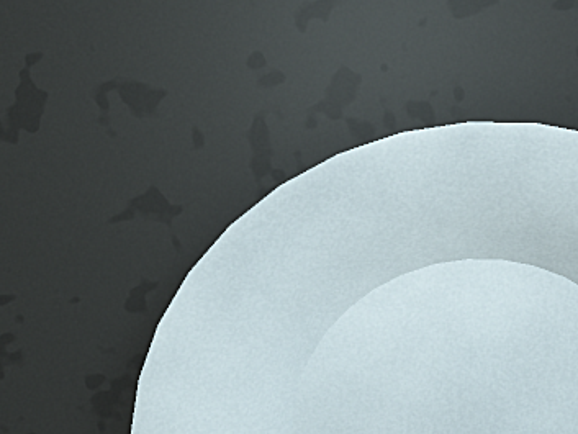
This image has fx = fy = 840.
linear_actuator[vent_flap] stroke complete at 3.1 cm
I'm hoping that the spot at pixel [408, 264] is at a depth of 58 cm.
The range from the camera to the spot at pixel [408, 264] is 18 cm.
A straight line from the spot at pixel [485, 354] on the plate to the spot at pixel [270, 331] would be 5 cm long.
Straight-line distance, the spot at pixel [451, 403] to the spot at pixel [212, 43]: 9 cm.
